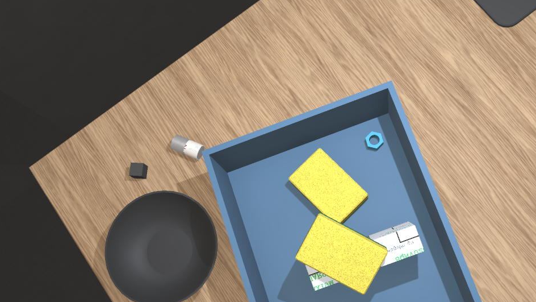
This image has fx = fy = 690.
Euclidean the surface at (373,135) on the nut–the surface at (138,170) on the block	390 mm
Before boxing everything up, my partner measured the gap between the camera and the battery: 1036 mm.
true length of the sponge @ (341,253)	102 mm
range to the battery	1036 mm
